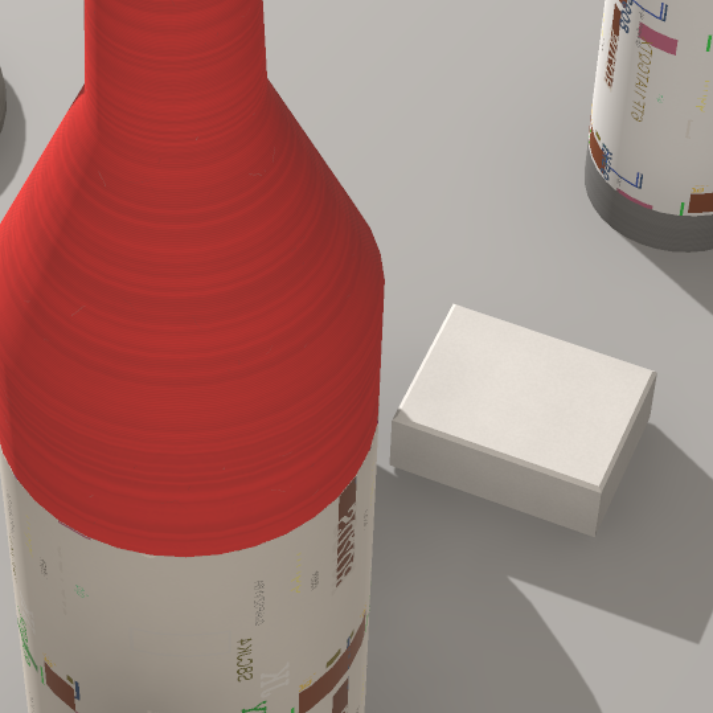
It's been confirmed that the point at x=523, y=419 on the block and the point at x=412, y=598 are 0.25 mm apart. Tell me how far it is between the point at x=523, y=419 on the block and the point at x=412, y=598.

It looks closer to 53 mm, so I'd double-check that 0.25 mm.

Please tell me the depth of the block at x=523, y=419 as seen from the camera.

760 mm.

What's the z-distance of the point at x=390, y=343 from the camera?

802 mm.

